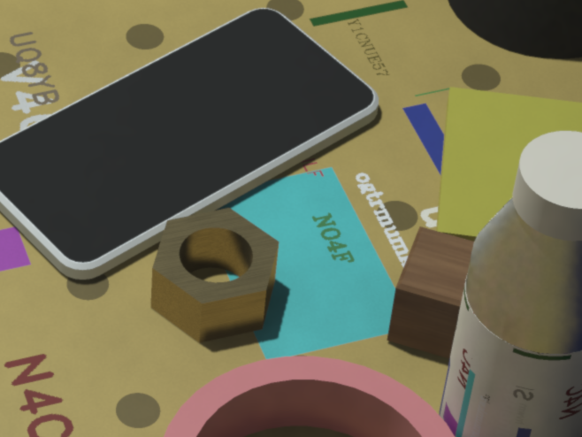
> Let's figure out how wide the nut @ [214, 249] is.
Approximately 4 centimeters
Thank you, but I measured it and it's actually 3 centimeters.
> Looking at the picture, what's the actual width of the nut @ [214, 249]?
3 centimeters
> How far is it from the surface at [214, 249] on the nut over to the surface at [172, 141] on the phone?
Approximately 4 centimeters
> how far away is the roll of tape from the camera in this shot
Approximately 53 centimeters
